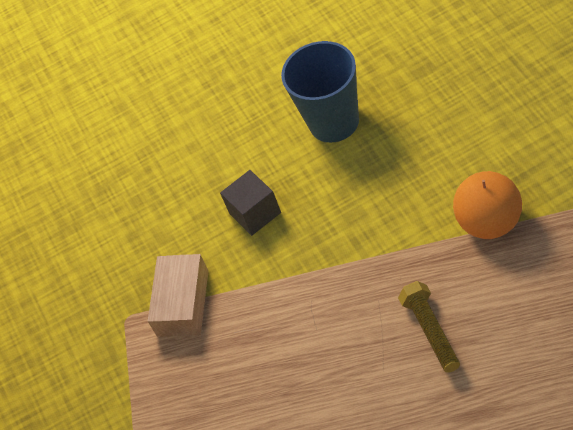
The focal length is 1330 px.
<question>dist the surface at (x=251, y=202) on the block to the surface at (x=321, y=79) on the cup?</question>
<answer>157 mm</answer>
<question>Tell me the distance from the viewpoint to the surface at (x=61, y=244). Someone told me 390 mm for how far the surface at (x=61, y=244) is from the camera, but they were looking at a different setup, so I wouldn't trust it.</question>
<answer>1337 mm</answer>
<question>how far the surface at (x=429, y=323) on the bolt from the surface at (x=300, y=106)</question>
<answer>256 mm</answer>
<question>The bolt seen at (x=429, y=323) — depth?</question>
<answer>1173 mm</answer>
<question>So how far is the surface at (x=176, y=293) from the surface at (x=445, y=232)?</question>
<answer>258 mm</answer>
